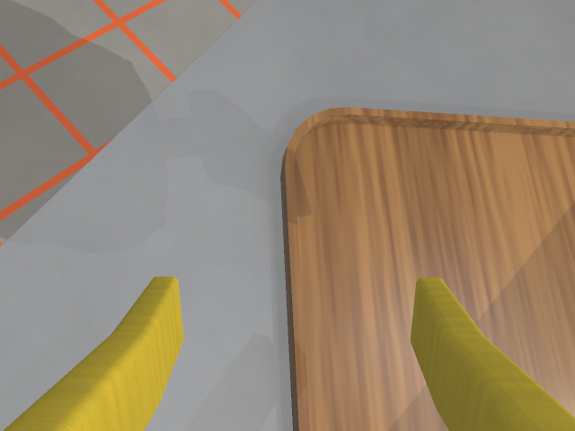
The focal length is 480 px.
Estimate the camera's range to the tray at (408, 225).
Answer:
Estimated at 20.1 cm.
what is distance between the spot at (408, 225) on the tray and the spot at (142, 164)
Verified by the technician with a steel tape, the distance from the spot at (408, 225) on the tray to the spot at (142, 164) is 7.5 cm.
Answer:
It comes to 7.5 cm.
